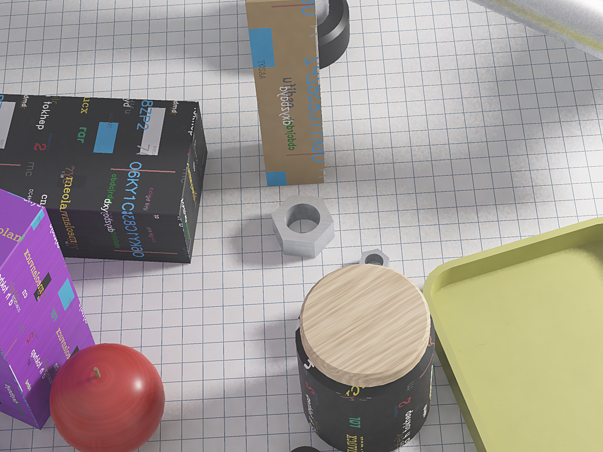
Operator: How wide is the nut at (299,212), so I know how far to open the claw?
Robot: approx. 43 millimetres
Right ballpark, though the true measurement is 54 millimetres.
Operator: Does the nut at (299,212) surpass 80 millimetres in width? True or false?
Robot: false
